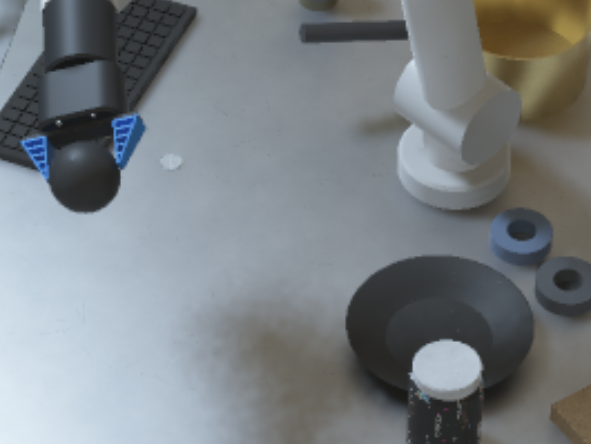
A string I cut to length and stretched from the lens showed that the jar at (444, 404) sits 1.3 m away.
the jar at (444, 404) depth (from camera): 1.3 m
